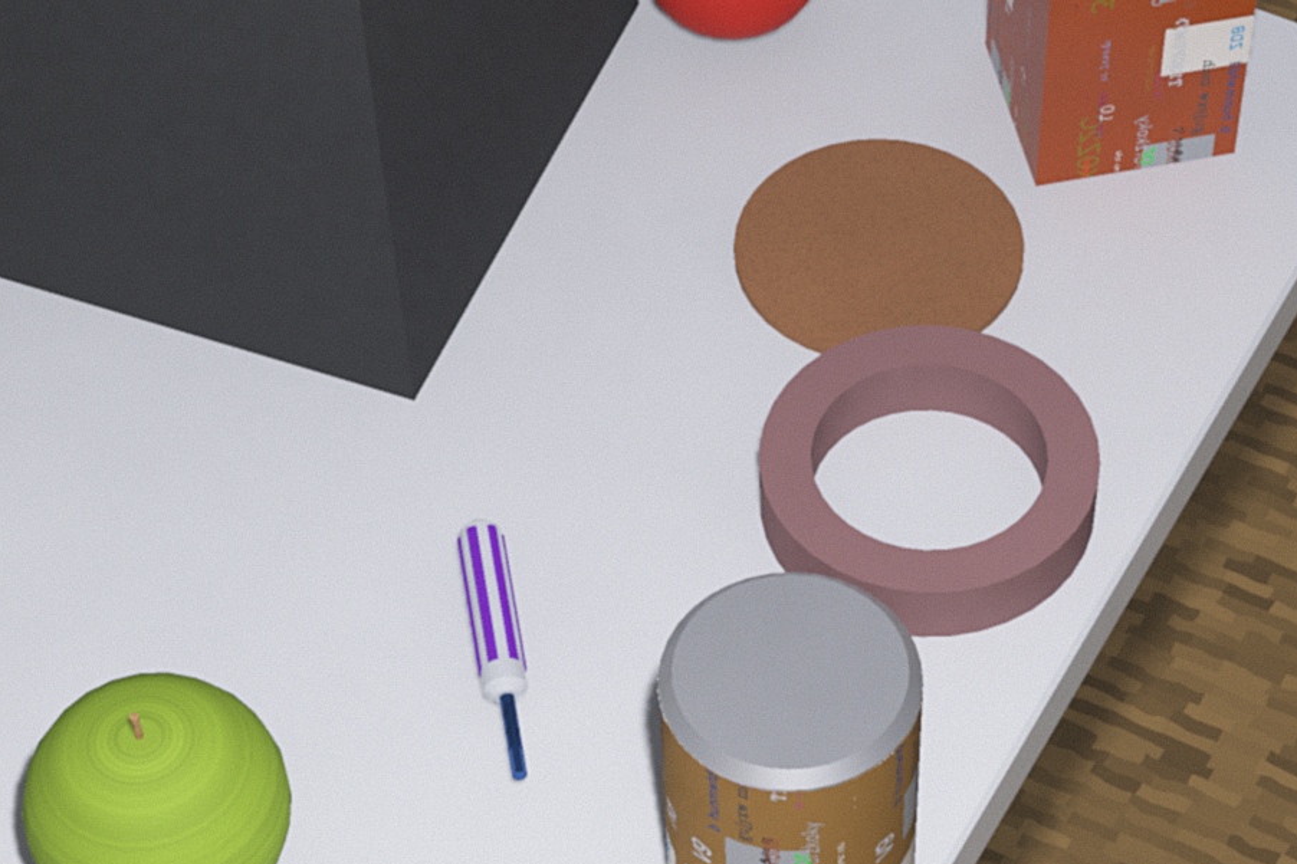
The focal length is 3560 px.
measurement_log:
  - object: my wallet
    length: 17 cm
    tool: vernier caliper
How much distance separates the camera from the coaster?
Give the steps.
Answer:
Actual span ≈ 9.9 cm
Edges: (735, 260), (1019, 222)
Span in the image = √((1019 - 735)² + (260 - 222)²) = 287 px
Distance from the camera = focal length · actual span / span in the image = 3560 · 9.9 / 287 = 122.8 cm
